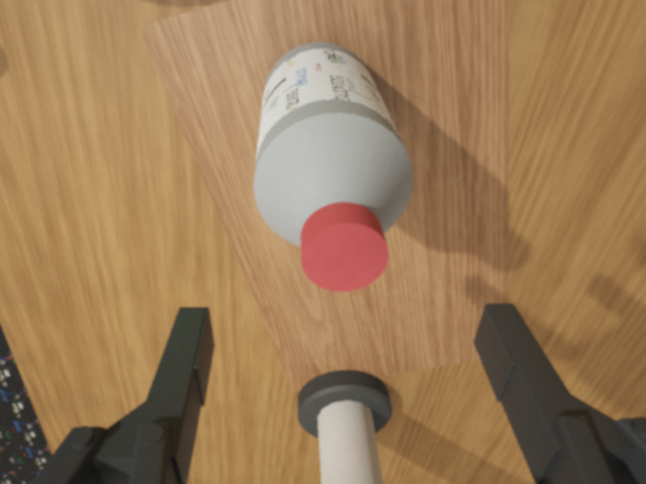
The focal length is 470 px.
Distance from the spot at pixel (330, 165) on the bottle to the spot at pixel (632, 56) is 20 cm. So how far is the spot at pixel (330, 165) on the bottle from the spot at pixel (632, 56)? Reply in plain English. 20 cm
